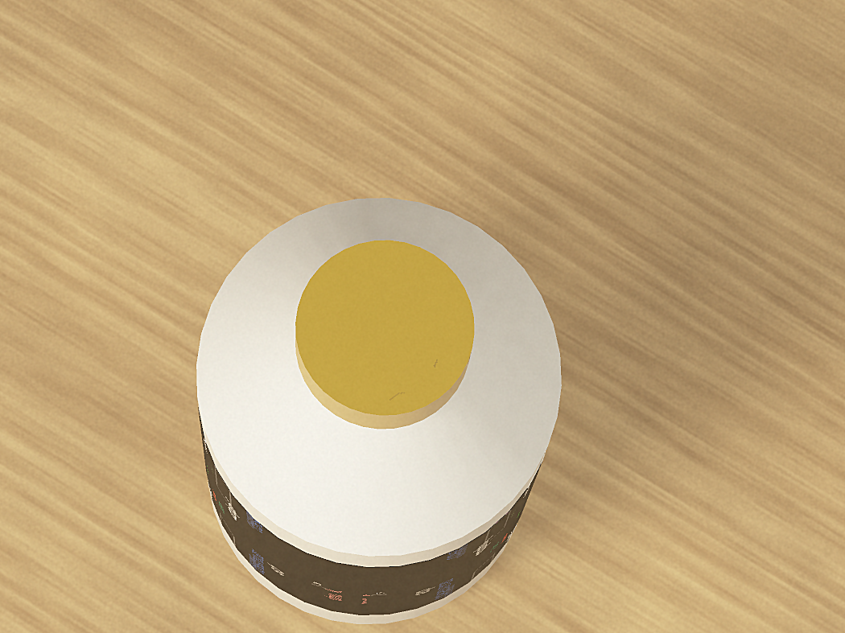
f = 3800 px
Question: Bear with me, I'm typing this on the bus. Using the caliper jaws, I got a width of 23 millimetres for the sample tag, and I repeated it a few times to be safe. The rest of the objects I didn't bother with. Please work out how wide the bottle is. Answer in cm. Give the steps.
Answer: Distance from the camera ≈ 67.3 cm
Edge pixels: (199, 352), (540, 466)
Size in pixels = √((540 - 199)² + (466 - 352)²) = 360 px
Physical size = distance from the camera × size in pixels / focal length = 67.3 × 360 / 3800 = 6.4 cm
